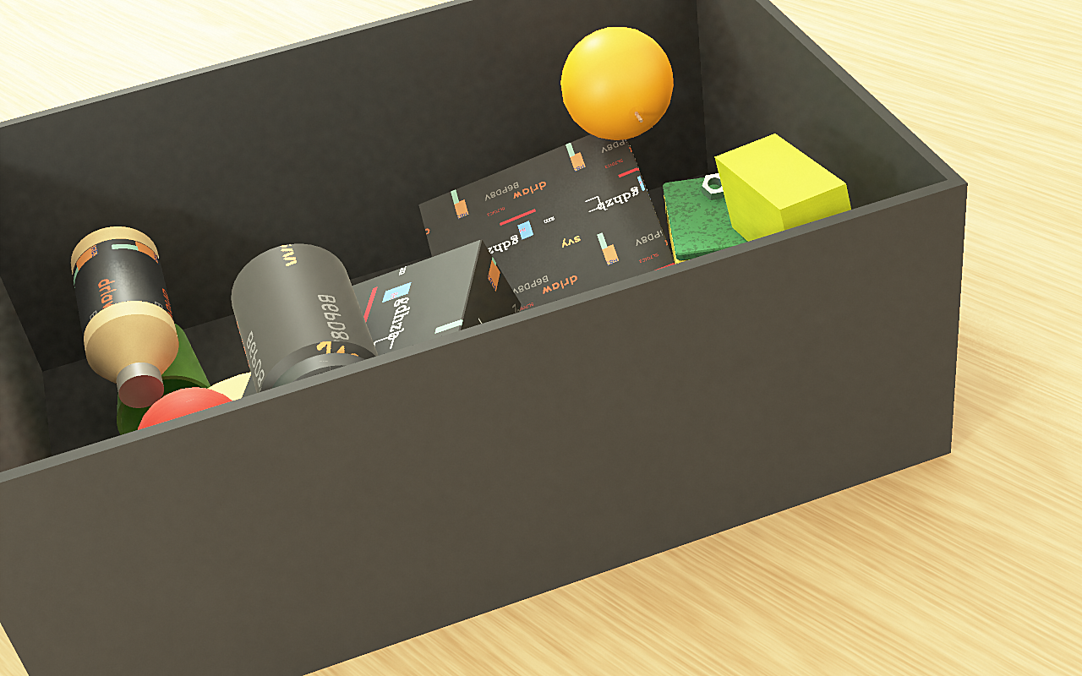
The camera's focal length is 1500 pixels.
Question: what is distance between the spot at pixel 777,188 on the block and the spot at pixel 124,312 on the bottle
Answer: 449 mm

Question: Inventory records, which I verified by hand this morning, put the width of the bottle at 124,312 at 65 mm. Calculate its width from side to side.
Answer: 65 mm

